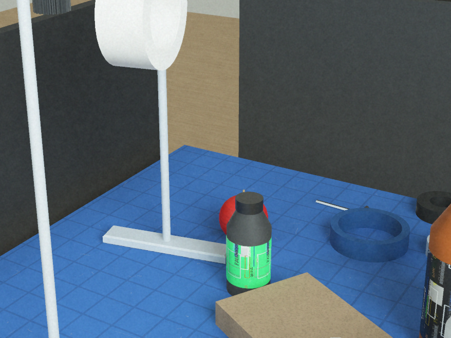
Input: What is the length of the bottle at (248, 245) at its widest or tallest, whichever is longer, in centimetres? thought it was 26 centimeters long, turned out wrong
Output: Roughly 10.8 centimeters.
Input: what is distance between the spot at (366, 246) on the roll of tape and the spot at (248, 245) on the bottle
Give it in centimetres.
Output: ~17.1 centimeters
